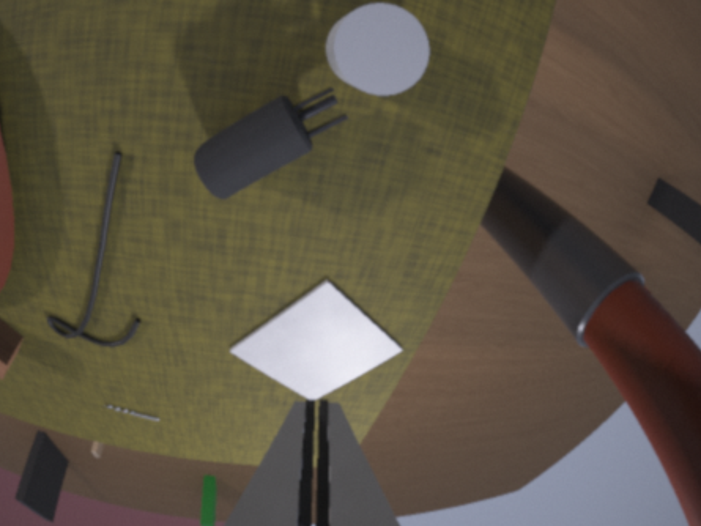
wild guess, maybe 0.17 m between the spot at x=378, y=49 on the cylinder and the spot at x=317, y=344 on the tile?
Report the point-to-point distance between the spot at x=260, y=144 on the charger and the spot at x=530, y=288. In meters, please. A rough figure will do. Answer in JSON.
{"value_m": 1.74}
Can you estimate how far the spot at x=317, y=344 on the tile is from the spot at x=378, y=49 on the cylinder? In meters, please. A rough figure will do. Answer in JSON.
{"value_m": 0.18}
